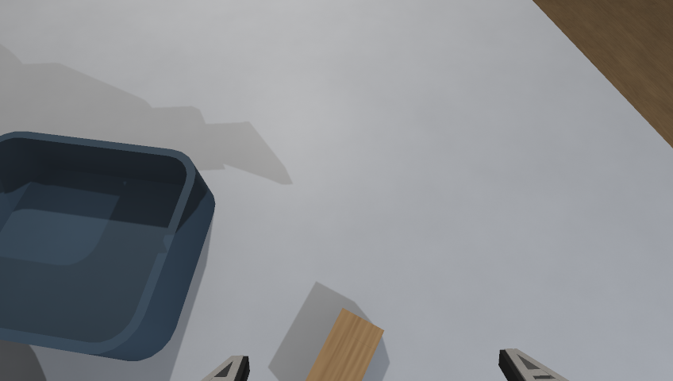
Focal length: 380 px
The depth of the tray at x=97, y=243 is 25.9 cm.
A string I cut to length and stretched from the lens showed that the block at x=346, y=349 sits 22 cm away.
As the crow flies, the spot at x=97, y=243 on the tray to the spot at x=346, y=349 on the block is 18.6 cm.
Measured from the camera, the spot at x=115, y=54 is 35.7 cm away.
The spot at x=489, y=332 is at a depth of 23.9 cm.
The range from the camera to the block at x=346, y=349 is 22 cm.
